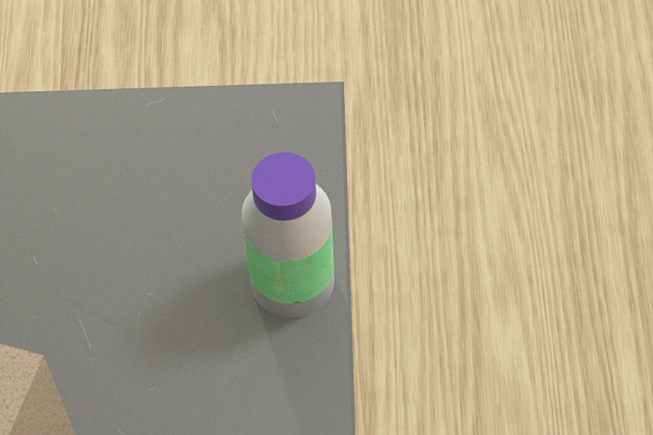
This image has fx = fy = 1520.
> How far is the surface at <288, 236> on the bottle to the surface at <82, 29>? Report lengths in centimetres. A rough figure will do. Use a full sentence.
Between the surface at <288, 236> on the bottle and the surface at <82, 29>, the distance is 118cm.
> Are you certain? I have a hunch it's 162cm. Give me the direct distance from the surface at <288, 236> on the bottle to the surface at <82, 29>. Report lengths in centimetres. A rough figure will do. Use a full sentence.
The 3D distance between the surface at <288, 236> on the bottle and the surface at <82, 29> comes to 118cm.
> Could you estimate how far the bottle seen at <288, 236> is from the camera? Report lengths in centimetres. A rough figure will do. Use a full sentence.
Measured from the camera, the bottle seen at <288, 236> is 72cm away.
